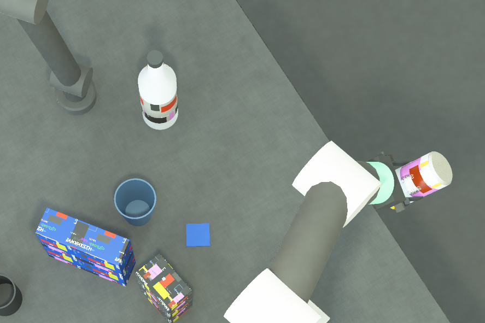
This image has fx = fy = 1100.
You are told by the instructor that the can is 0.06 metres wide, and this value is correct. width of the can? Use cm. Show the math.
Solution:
Real size ≈ 6.0 cm (your figure)
Answer: 6.0 cm
